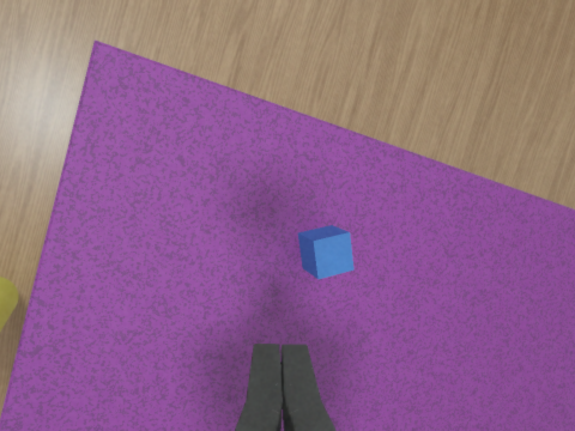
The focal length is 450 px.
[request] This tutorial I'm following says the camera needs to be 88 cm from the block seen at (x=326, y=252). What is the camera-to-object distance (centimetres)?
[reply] 31.5 cm
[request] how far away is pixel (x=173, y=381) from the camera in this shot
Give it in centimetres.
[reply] 31.9 cm
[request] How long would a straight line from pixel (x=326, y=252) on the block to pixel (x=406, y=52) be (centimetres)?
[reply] 98.6 cm
